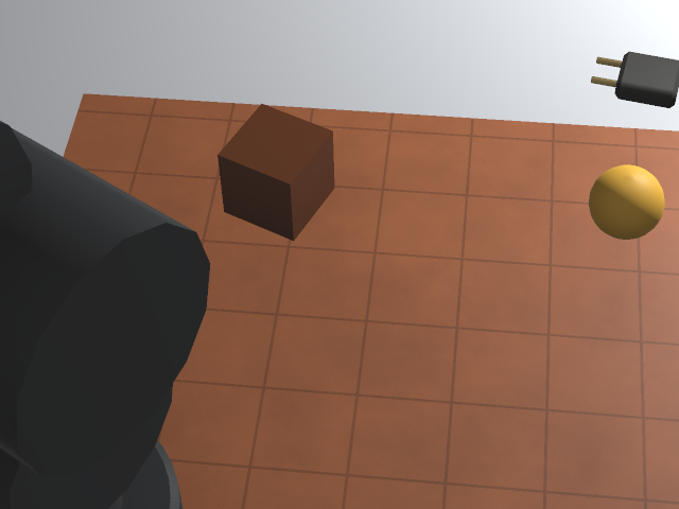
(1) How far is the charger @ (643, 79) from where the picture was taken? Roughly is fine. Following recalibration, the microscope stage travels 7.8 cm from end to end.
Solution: 94 cm
